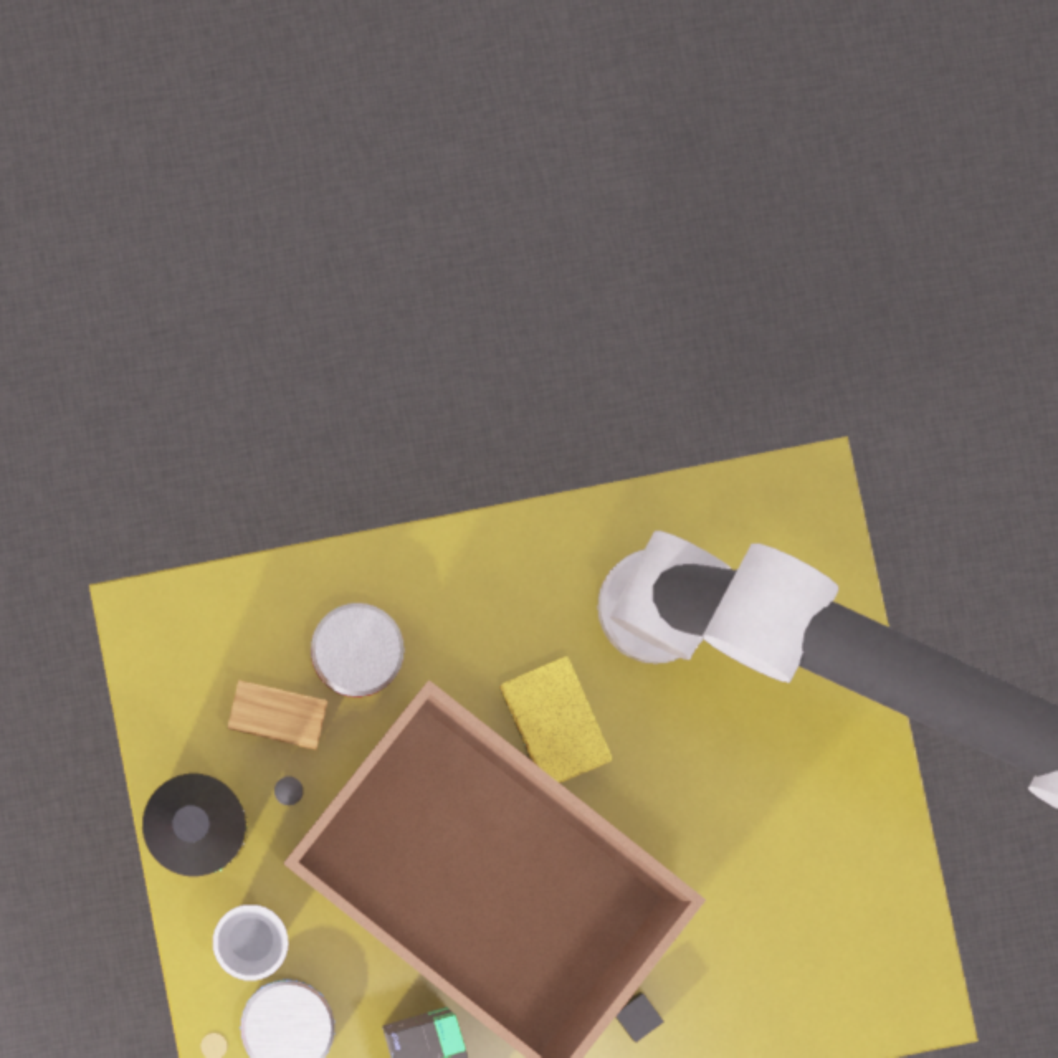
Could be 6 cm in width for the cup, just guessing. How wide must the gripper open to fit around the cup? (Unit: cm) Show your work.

Distance from the camera ≈ 291.8 cm
Endpoints: (224, 917), (275, 967)
Apparent span = √((275 - 224)² + (967 - 917)²) = 71 px
Focal length ≈ 3220 px
True span = distance from the camera × apparent span / focal length = 291.8 × 71 / 3220 = 6.4 cm
